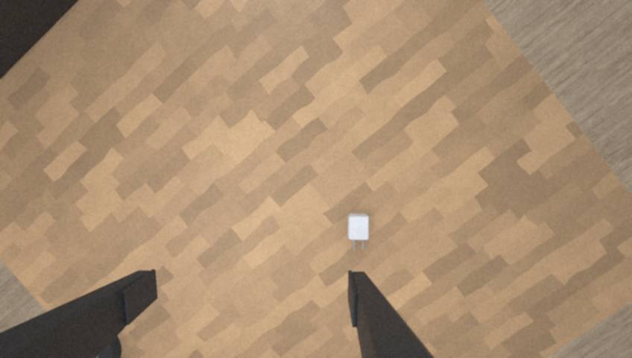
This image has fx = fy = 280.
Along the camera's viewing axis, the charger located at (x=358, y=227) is 389 mm out.
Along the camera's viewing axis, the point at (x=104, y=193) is 426 mm out.
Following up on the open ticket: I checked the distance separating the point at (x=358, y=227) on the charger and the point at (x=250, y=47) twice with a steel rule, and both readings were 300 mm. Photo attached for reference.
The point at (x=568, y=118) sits 386 mm from the camera.
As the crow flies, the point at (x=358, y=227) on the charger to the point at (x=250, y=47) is 300 mm.
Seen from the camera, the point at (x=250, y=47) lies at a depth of 400 mm.
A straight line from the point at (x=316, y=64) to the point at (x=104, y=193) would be 378 mm long.
